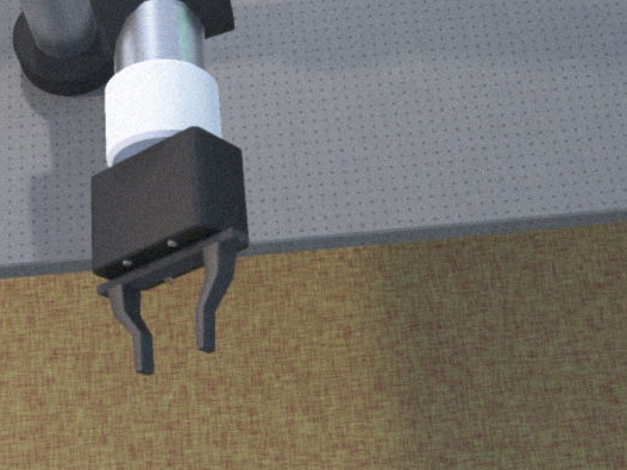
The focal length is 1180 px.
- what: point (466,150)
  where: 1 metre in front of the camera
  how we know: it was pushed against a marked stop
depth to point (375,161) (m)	0.996
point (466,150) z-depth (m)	1
